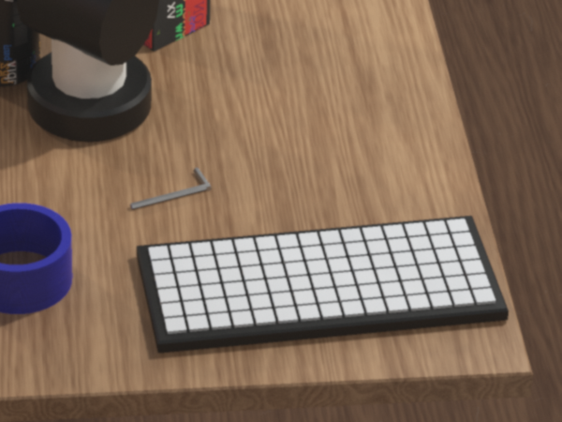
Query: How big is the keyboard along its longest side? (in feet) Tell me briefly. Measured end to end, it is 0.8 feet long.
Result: 0.8 feet, as you mentioned.
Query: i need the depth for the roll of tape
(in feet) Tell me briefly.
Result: Depth: 6 feet.
